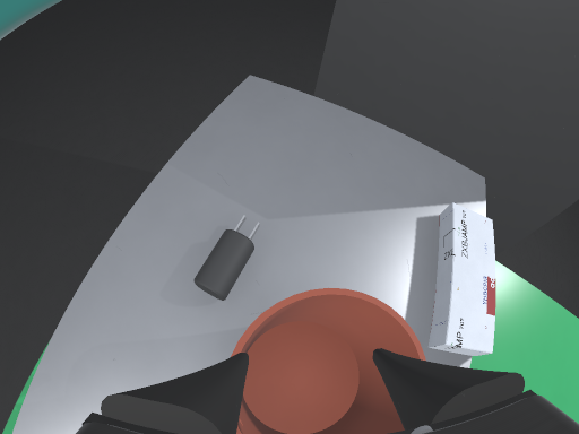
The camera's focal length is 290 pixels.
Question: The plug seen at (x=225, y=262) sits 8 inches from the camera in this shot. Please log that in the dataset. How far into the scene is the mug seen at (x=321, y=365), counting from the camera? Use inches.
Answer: 8 inches

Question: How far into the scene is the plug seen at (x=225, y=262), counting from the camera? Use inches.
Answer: 8 inches

